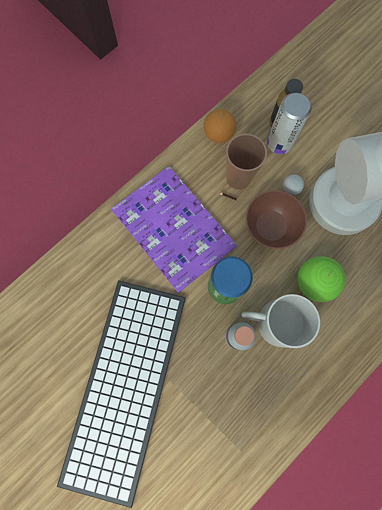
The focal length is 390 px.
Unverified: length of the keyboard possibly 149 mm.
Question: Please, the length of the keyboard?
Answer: about 356 mm

